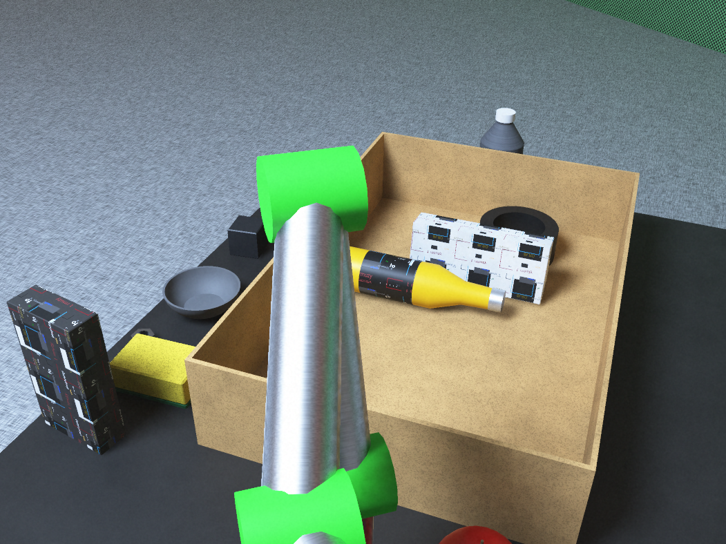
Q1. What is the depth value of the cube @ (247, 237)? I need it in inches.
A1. 43.5 inches.

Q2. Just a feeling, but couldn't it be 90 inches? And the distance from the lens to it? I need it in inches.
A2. 43.5 inches.

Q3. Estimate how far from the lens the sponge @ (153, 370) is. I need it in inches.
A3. 33.8 inches.

